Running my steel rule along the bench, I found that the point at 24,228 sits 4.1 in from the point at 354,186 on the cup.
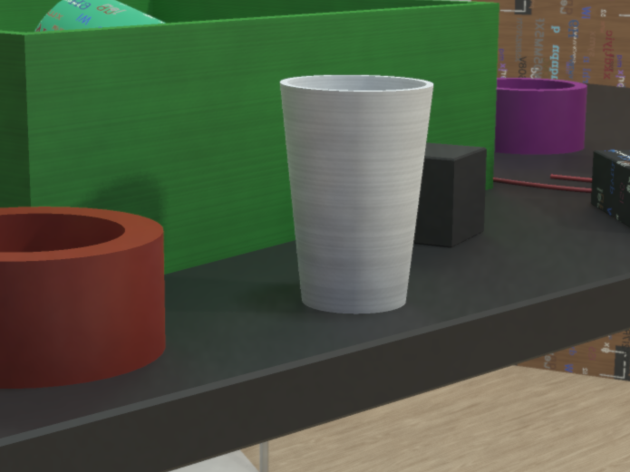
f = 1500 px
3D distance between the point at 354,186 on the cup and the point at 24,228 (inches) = 4.1
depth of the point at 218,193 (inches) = 22.2
